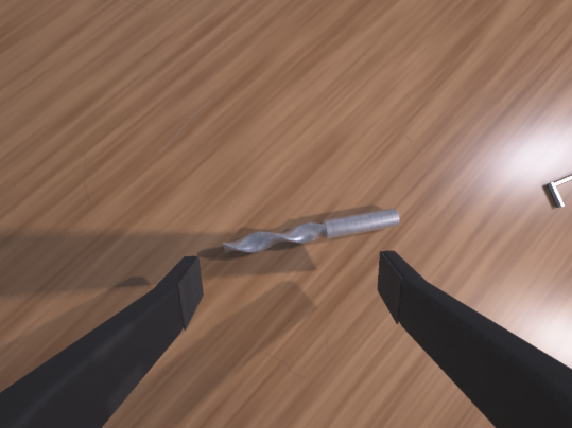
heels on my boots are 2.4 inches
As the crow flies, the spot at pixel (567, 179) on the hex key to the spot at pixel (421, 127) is 4 inches.
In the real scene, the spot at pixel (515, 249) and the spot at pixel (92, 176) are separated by 9 inches, point to point.
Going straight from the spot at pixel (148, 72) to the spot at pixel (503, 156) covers 8 inches.
